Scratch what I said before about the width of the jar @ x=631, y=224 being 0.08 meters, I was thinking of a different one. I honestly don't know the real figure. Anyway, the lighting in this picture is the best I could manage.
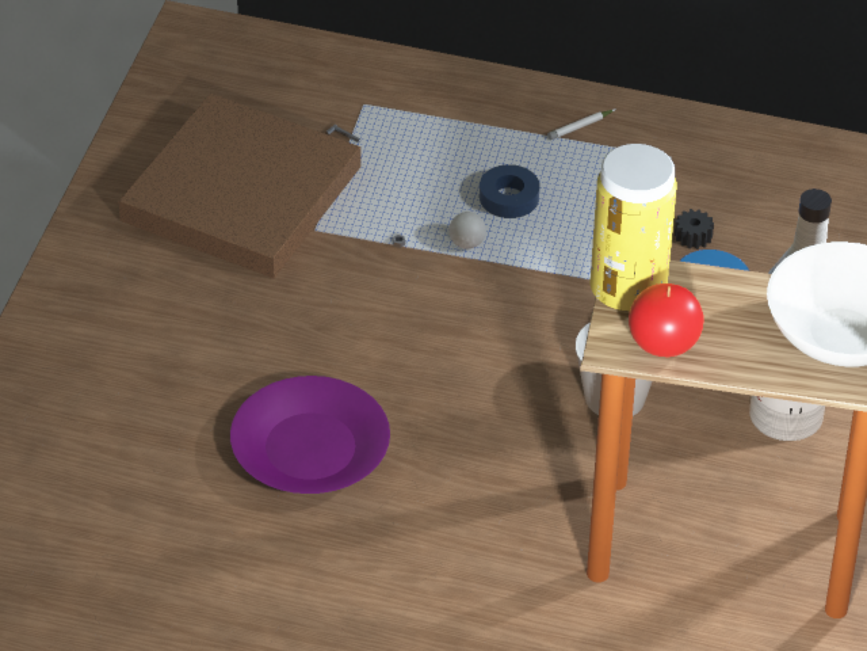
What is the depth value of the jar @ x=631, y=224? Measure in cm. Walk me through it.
Physical size ≈ 7.0 cm
Opposite edges: (594, 224), (671, 230)
Apparent size = √((671 − 594)² + (230 − 224)²) = 77 px
Focal length ≈ 3160 px
Distance from the camera = focal length × physical size / apparent size = 3160 × 7.0 / 77 = 287.3 cm
